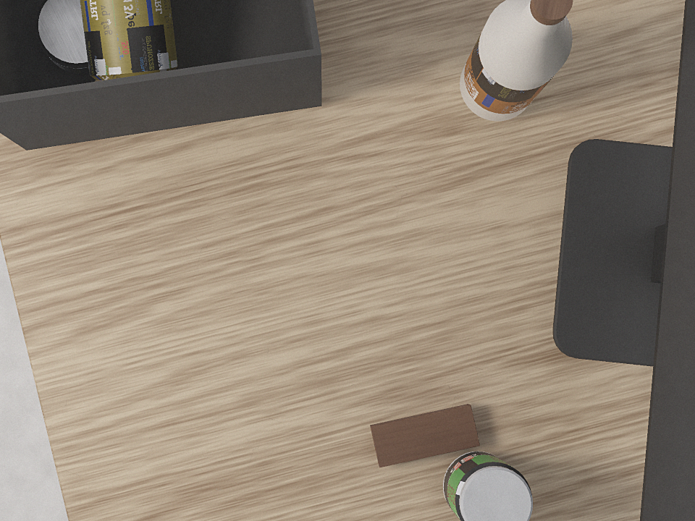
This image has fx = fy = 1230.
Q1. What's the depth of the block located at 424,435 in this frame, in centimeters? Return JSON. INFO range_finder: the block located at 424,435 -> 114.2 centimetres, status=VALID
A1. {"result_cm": 114.2}

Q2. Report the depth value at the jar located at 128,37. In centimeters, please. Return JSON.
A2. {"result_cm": 107.5}

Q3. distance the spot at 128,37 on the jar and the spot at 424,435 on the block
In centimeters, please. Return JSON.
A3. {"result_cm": 45.1}

